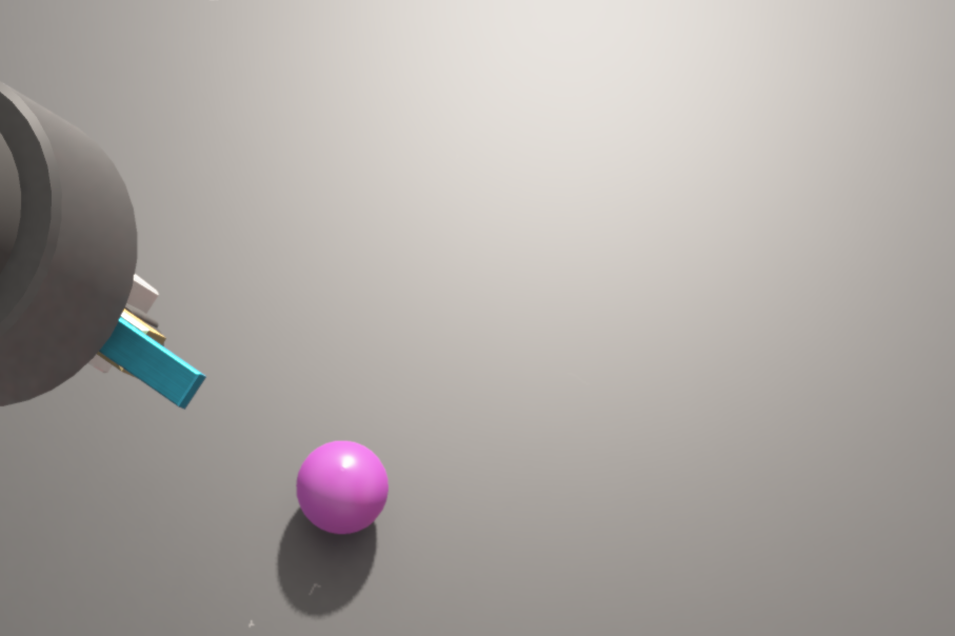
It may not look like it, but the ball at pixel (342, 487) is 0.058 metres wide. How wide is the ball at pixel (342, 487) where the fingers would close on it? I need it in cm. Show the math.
Real size ≈ 5.8 cm (as stated)
There's nothing to calculate: the width is 5.8 cm.
